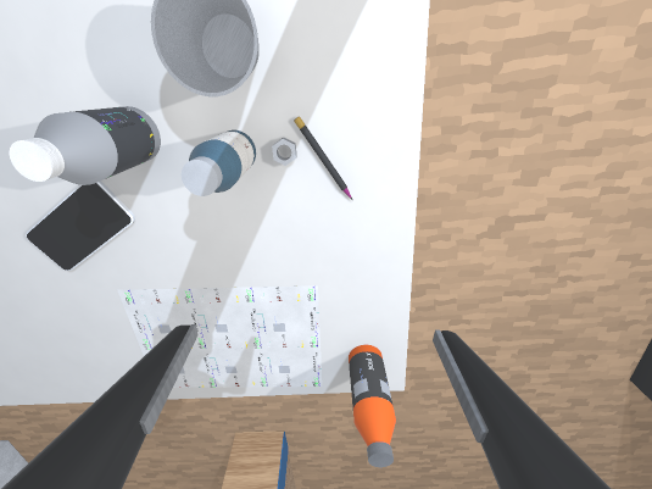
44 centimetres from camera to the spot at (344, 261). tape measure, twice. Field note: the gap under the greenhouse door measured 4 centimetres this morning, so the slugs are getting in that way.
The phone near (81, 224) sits 40 centimetres from the camera.
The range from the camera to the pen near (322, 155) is 37 centimetres.
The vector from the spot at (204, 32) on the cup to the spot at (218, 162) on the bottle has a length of 15 centimetres.
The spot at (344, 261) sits 44 centimetres from the camera.
